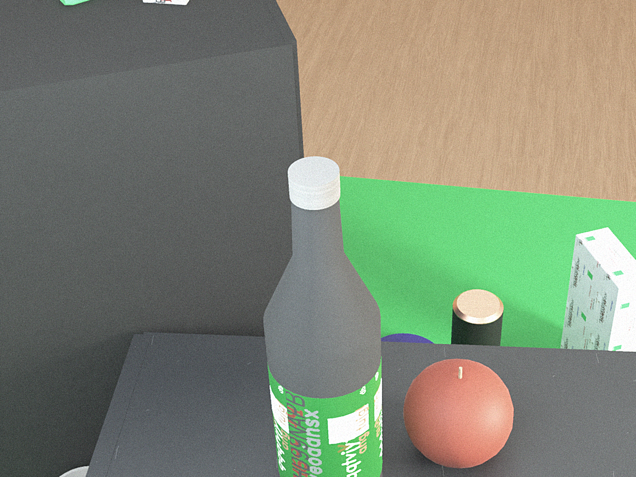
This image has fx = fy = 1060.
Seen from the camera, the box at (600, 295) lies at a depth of 1.111 m.
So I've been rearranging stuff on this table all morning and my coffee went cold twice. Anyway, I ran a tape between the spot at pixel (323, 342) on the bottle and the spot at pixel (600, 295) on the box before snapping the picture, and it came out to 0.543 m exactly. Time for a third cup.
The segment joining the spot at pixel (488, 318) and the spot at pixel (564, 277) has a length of 0.282 m.
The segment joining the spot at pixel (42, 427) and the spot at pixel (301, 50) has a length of 2.927 m.
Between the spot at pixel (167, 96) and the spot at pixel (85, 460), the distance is 0.411 m.
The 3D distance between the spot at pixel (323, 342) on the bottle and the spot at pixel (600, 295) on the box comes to 0.543 m.
